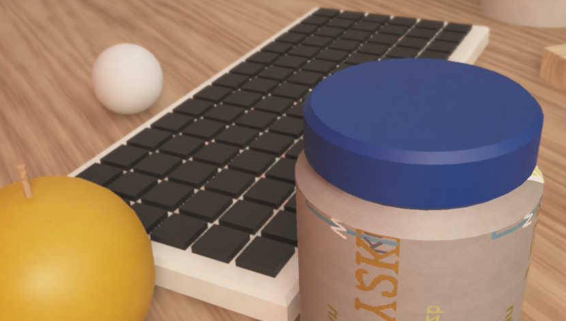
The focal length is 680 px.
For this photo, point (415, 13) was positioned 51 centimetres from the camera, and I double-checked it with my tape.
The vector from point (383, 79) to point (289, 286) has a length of 8 centimetres.
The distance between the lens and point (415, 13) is 51 centimetres.
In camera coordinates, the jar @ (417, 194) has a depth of 14 centimetres.
